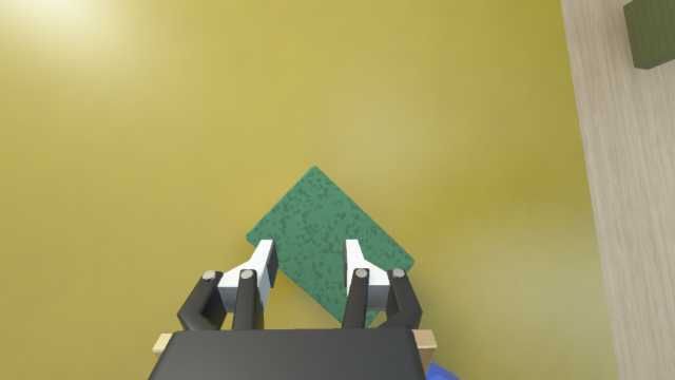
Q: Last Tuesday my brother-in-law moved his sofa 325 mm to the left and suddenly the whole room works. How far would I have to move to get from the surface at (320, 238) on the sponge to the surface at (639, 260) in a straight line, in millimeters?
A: 2072 mm
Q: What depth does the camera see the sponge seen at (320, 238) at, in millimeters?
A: 166 mm
